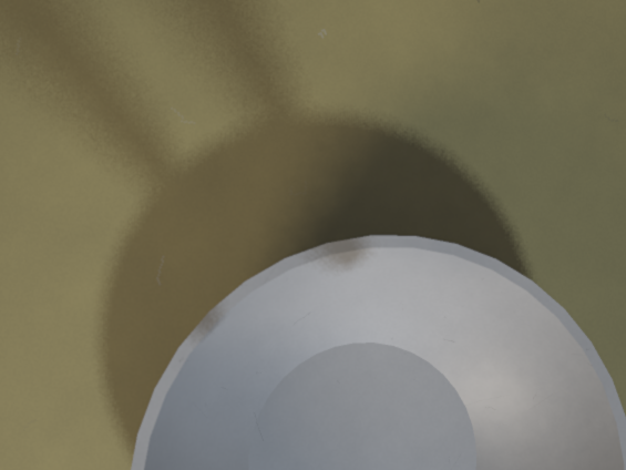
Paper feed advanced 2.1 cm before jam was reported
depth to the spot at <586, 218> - 22 cm.
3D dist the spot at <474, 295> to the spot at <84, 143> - 12 cm.
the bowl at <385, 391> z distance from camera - 20.3 cm.
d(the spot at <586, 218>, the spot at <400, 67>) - 7.7 cm.
